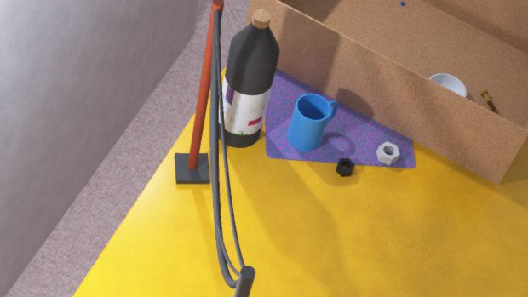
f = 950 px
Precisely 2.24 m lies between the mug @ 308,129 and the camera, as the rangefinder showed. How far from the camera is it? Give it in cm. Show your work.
Distance from the camera ≈ 224.0 cm (given)
So the depth is 224.0 cm.
